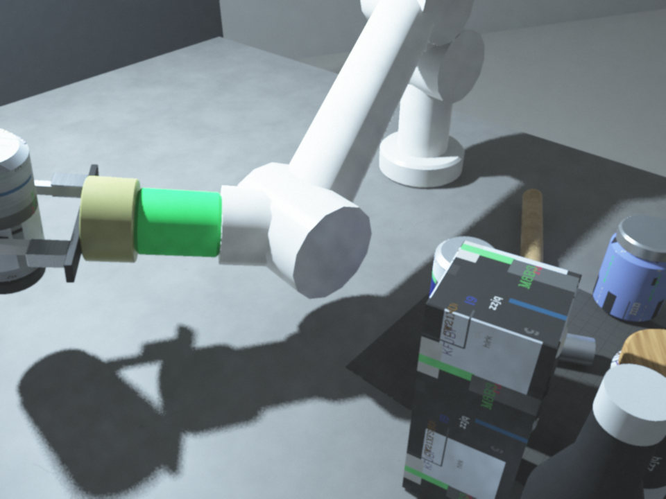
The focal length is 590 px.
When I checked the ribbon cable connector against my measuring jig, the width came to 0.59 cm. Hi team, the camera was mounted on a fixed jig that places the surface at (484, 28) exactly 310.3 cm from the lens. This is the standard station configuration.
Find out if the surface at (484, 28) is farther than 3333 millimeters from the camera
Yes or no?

No

